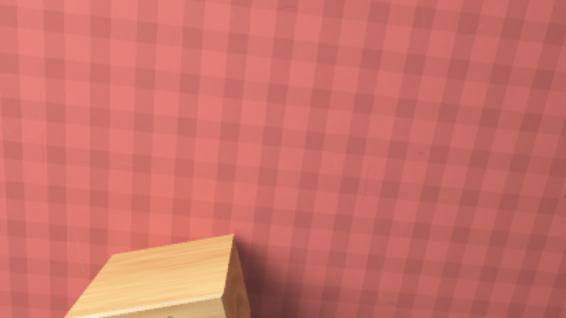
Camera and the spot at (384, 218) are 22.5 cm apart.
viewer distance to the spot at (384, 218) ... 22.5 cm
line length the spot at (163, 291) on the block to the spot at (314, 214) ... 9.2 cm
